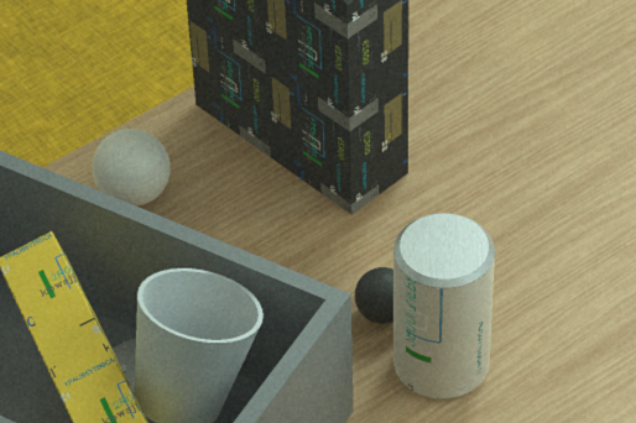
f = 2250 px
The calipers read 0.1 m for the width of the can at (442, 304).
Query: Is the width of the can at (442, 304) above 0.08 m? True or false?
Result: True
